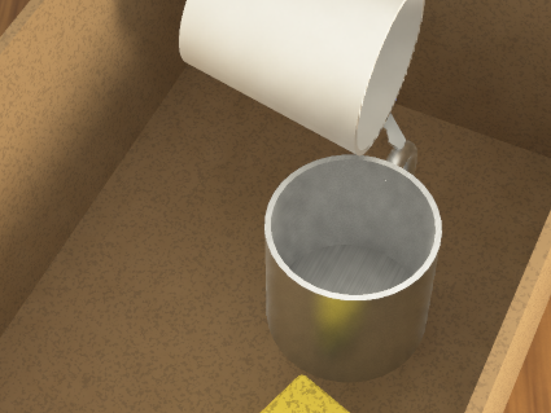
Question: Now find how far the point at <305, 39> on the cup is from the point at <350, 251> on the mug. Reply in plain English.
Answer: About 0.15 m.

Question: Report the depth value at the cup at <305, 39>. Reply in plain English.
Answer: Close to 0.597 m.

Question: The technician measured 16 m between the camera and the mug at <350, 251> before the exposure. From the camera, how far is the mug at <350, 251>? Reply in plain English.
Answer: That 16 m doesn't fit this picture. I'd estimate 0.702 m.

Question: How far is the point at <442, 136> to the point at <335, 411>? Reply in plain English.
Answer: approx 0.208 m

